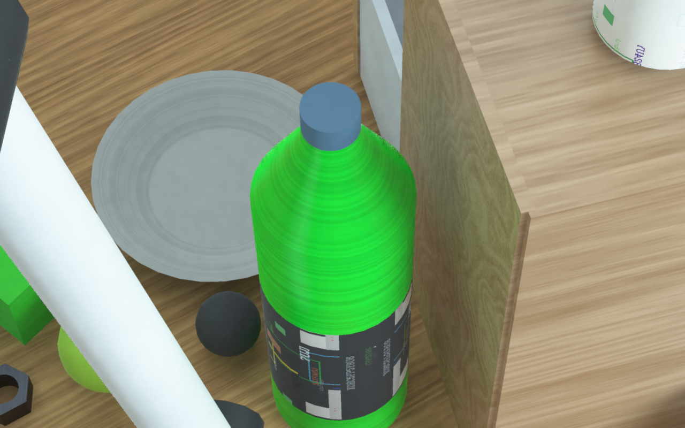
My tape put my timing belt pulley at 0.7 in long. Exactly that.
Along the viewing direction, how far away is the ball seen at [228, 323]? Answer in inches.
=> About 39.5 in.
